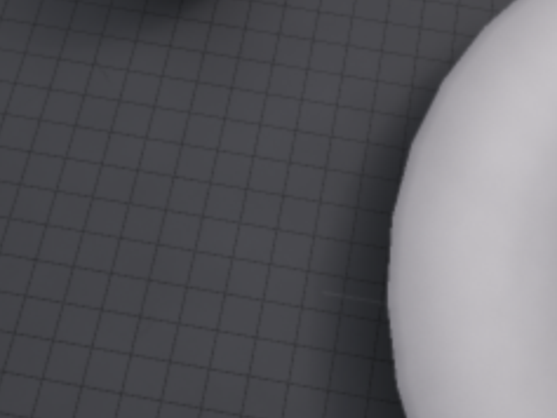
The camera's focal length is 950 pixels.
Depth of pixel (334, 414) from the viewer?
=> It's 23.1 centimeters away.
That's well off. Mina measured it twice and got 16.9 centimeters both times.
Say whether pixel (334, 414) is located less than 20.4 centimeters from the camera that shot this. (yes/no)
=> Yes.
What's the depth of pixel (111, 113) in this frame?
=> 19.2 centimeters from the camera.
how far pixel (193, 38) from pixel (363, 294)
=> I get 6.5 centimeters.
